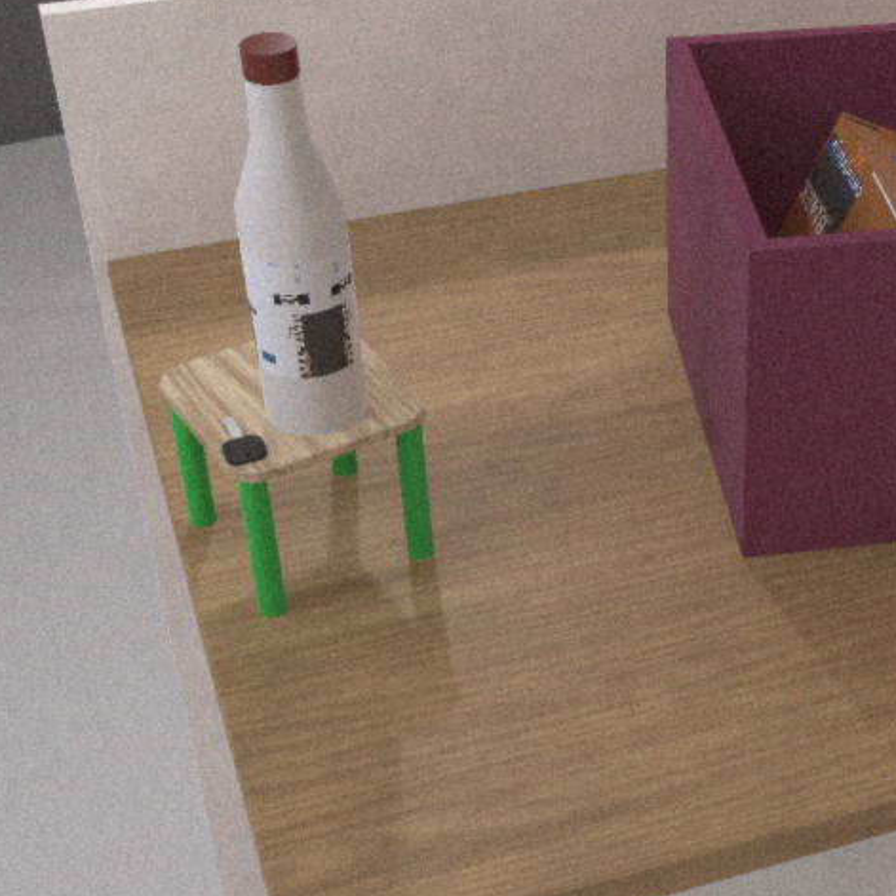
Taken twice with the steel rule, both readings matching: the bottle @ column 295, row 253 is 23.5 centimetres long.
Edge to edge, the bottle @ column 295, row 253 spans 5.9 centimetres.
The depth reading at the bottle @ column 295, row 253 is 106.9 centimetres.
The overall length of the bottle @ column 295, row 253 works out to 23.5 centimetres.
